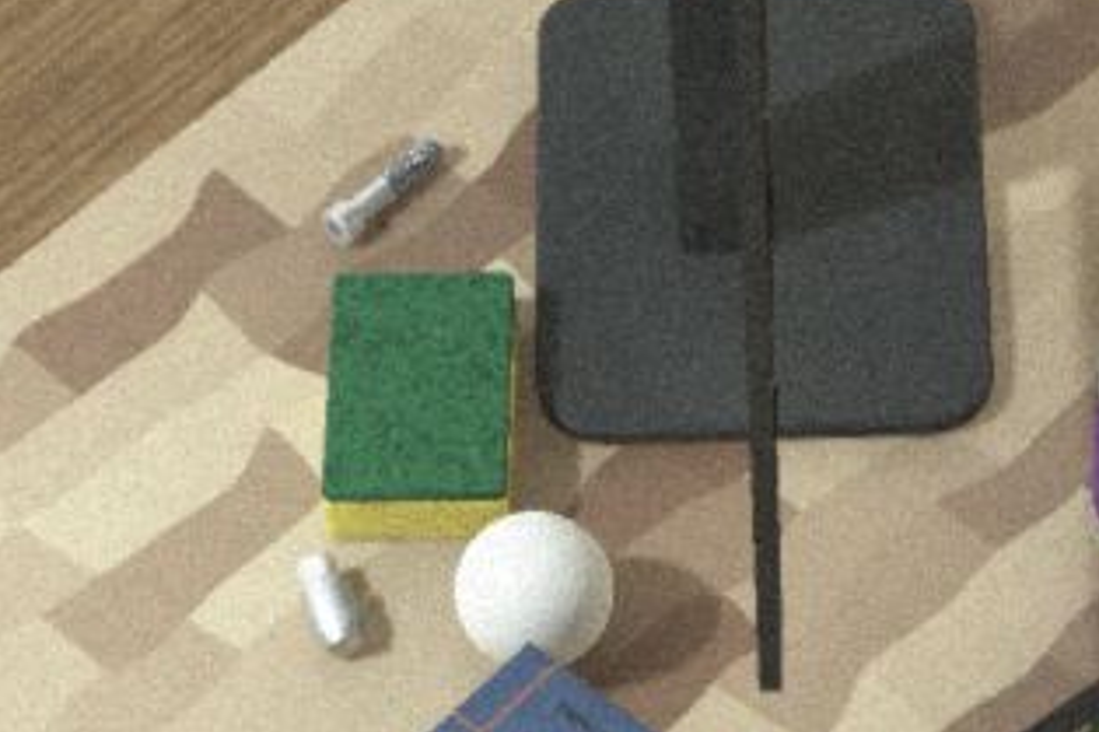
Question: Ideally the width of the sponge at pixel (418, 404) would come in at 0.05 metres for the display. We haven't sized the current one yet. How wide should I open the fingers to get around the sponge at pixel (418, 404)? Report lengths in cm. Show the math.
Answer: Distance from the camera: about 235.5 cm
Opposite edges: (327, 406), (512, 406)
Apparent size = 512 - 327 = 185 px
Focal length: about 6430 px
Real size = distance from the camera * apparent size / focal length = 235.5 * 185 / 6430 = 6.8 cm
